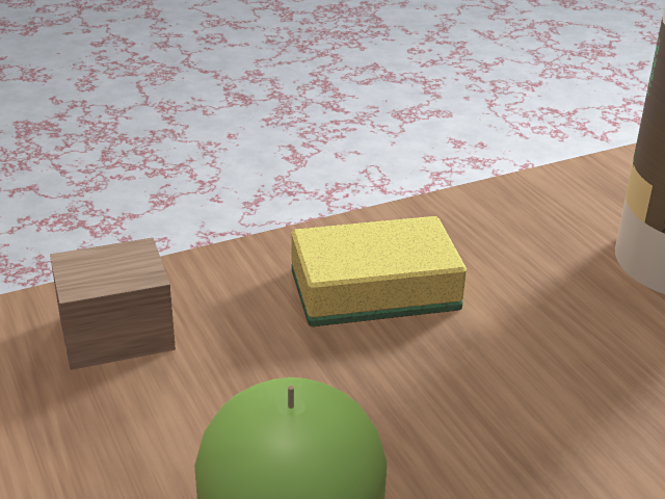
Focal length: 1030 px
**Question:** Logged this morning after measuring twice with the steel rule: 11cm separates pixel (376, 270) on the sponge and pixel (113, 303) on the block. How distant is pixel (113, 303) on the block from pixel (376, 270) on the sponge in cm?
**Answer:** 11 centimeters

